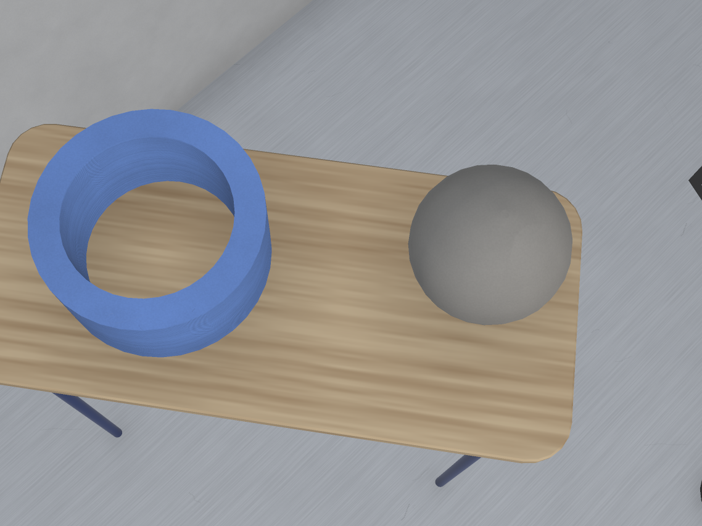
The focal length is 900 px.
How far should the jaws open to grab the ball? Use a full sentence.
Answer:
For the ball, the width is 6.8 cm.
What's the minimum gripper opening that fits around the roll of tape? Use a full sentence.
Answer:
The roll of tape has a width of 10.3 cm.
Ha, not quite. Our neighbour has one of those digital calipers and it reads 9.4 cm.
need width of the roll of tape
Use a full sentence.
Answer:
The width of the roll of tape is 9.4 cm.
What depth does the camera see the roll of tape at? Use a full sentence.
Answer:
The depth at the roll of tape is 38.8 cm.
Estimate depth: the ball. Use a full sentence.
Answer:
Seen from the camera, the ball lies at a depth of 33.1 cm.
